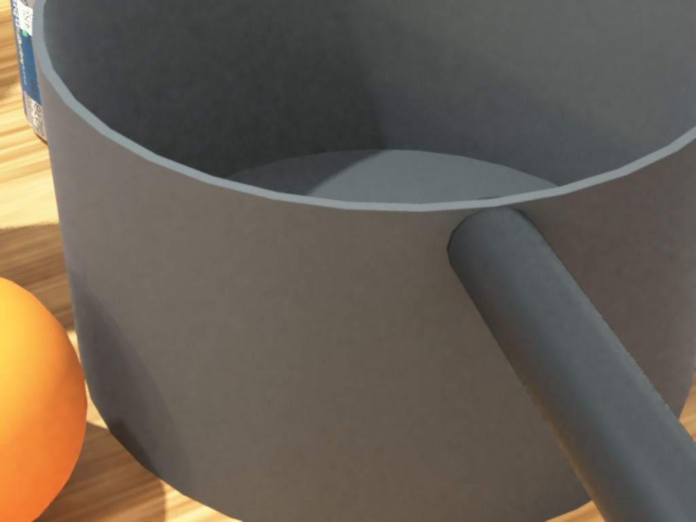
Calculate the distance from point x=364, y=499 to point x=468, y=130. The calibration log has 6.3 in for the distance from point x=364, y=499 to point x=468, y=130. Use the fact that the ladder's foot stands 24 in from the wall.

6.3 in

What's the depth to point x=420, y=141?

approximately 20.5 in

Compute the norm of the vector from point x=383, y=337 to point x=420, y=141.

approximately 6.8 in

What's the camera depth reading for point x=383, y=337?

approximately 14.1 in

